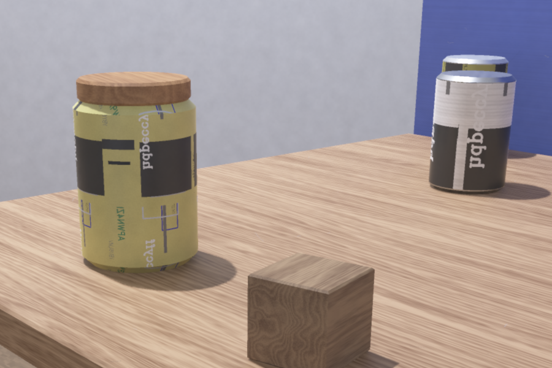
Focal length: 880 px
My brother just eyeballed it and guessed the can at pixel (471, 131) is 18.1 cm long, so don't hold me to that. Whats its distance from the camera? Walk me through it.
Real span ≈ 11.7 cm
Opposite edges: (467, 194), (476, 70)
Apparent span = √((476 - 467)² + (194 - 70)²) = 124 px
Distance from the camera = focal length · real span / apparent span = 880 · 11.7 / 124 = 83.0 cm
